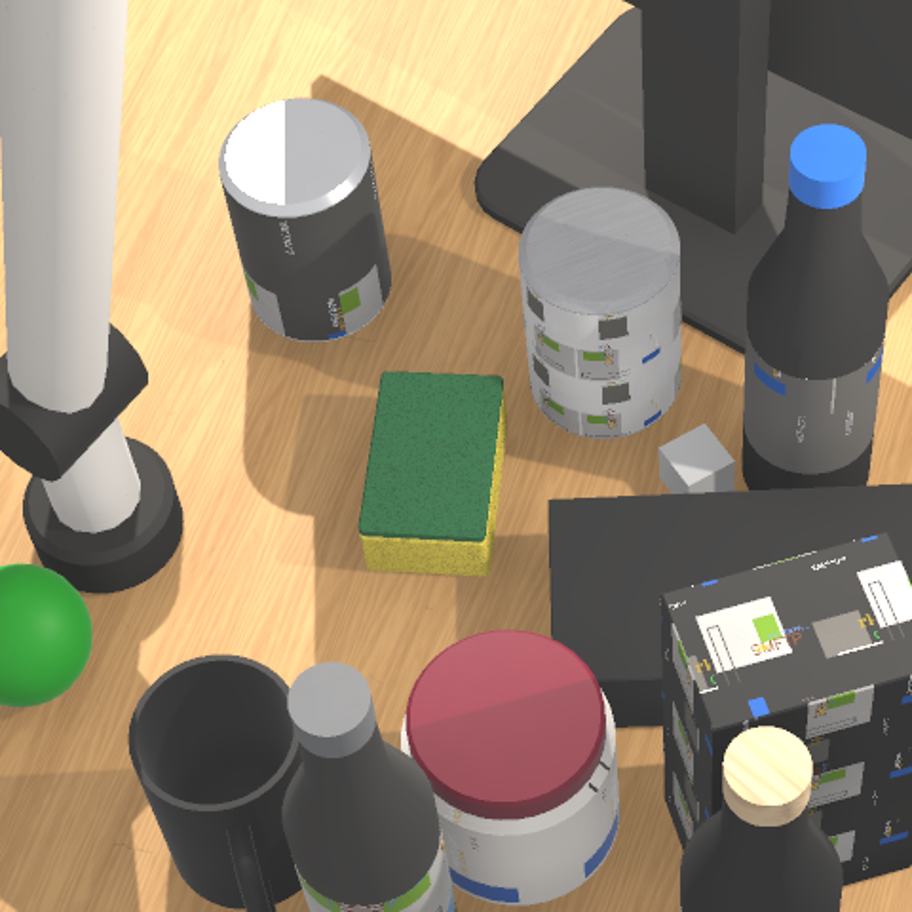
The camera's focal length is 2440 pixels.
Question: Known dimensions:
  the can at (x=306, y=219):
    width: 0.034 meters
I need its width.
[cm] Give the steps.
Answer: Actual size ≈ 3.4 cm (your figure)
There's nothing to calculate: the width is 3.4 cm.
